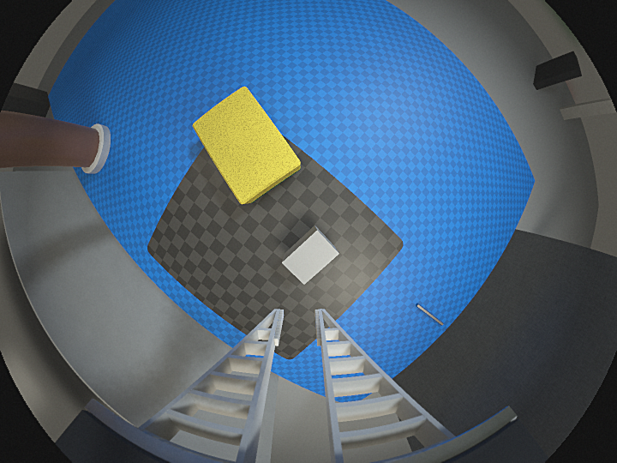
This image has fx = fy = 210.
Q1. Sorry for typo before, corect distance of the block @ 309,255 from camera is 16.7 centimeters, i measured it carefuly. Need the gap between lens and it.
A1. I'll go with the given 16.7 centimeters.

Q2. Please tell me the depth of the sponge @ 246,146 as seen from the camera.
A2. The depth is 14.8 centimeters.

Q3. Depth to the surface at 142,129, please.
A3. 16.6 centimeters.

